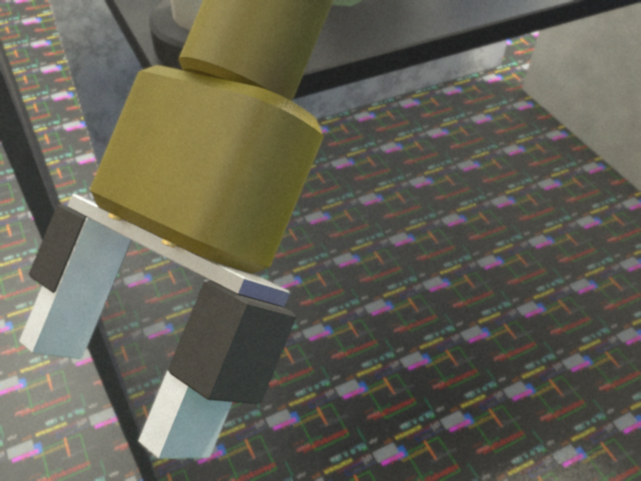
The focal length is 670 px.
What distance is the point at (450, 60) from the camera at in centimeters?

Its depth is about 216 cm.

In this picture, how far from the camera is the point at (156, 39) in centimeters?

Estimated at 64.6 cm.

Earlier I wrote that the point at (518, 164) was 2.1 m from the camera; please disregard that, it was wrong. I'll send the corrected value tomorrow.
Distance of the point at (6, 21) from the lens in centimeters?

Somewhere near 238.7 cm.

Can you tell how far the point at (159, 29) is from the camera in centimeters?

Around 64.2 cm.

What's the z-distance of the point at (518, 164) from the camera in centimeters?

194.9 cm, roughly.

